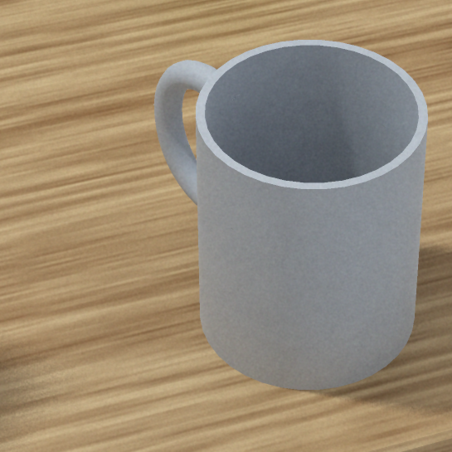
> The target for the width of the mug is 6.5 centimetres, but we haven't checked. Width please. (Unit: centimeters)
Roughly 7.6 centimetres.
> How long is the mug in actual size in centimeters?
Roughly 11.8 centimetres.
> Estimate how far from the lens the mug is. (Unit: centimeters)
Roughly 70.4 centimetres.
